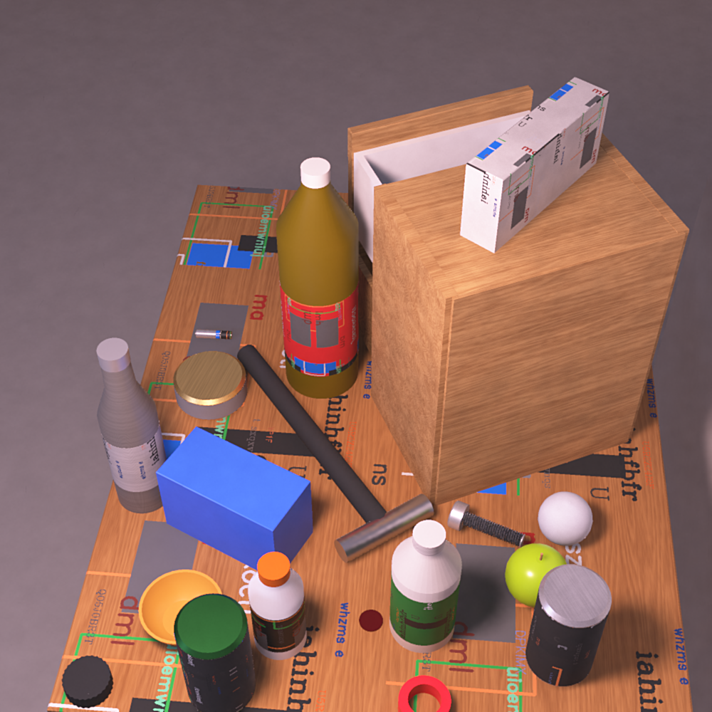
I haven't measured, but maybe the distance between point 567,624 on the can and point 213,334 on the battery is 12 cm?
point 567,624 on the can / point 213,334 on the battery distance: 60 cm
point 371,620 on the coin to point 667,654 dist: 30 cm
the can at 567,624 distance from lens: 102 cm
